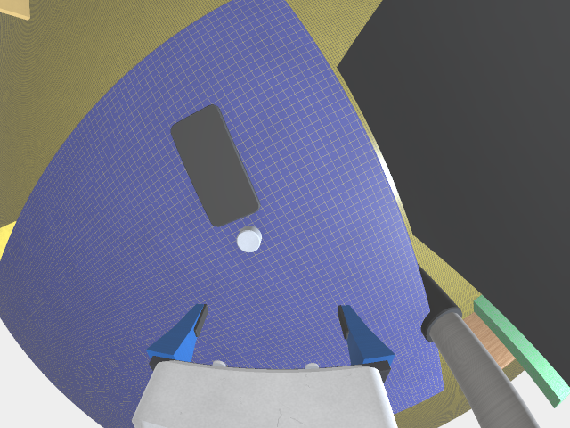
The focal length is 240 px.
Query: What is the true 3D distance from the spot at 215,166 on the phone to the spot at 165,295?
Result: In the real scene, the spot at 215,166 on the phone and the spot at 165,295 are separated by 9.6 in, point to point.
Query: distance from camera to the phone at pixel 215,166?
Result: Along the camera's viewing axis, the phone at pixel 215,166 is 12 in out.
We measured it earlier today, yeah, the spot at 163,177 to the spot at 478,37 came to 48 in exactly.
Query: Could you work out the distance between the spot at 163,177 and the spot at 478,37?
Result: The direct distance between the spot at 163,177 and the spot at 478,37 works out to 48 in.
